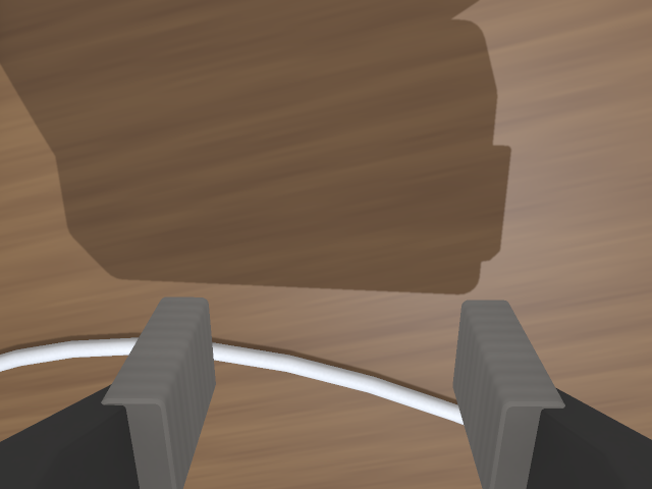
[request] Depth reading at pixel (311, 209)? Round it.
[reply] Approx. 14 centimetres
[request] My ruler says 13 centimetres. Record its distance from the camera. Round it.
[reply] 13 centimetres
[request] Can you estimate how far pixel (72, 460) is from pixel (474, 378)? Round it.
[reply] Approx. 6 centimetres
